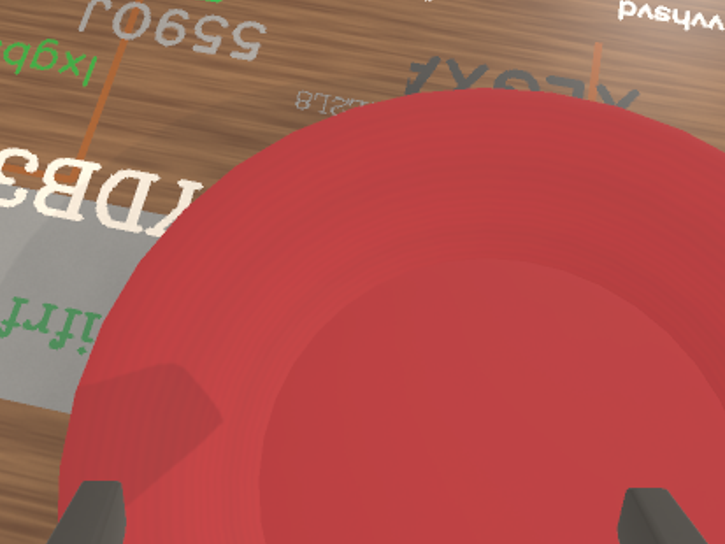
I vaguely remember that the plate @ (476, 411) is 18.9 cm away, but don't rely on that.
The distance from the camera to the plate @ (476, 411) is 19.8 cm.
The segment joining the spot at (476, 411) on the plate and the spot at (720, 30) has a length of 12.9 cm.
